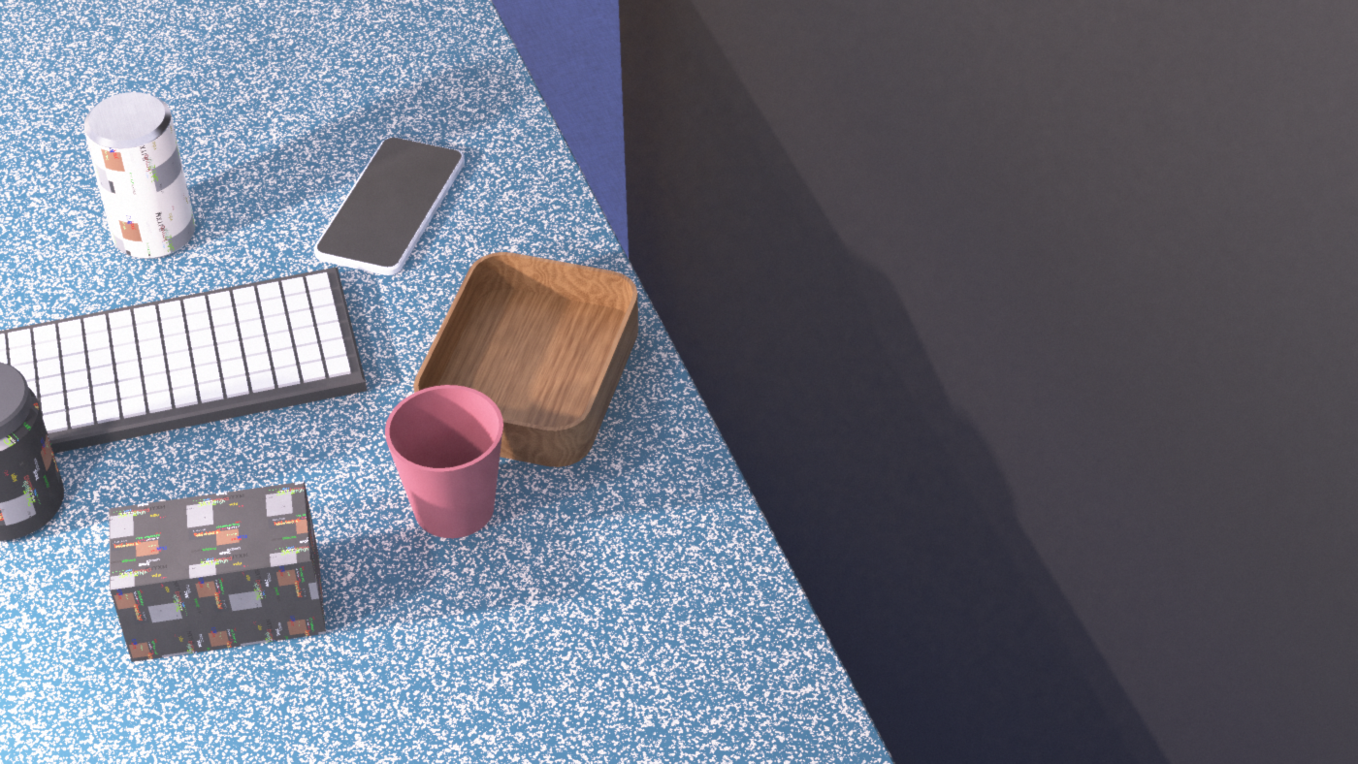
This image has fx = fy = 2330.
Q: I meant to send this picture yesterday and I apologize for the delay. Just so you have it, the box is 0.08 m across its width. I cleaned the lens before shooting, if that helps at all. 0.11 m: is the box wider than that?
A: No
